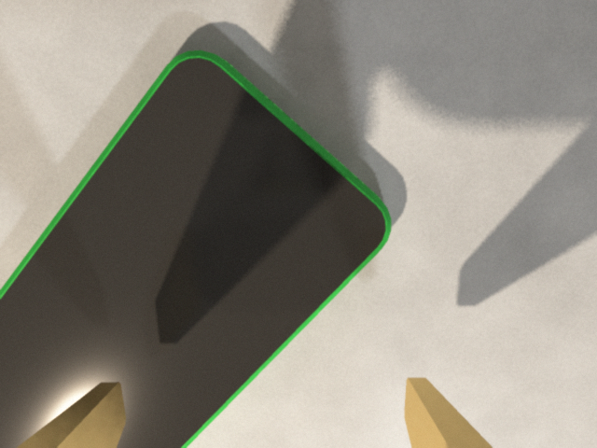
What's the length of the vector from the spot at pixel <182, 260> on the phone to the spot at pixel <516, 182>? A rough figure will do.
Roughly 0.1 m.
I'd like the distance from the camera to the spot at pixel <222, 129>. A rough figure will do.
That's 0.12 m.
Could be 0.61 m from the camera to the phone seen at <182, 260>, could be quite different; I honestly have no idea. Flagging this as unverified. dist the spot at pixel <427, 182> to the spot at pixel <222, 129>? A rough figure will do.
It's about 0.06 m.
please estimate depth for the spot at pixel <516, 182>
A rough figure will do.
Estimated at 0.13 m.
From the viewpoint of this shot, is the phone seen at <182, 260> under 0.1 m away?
no
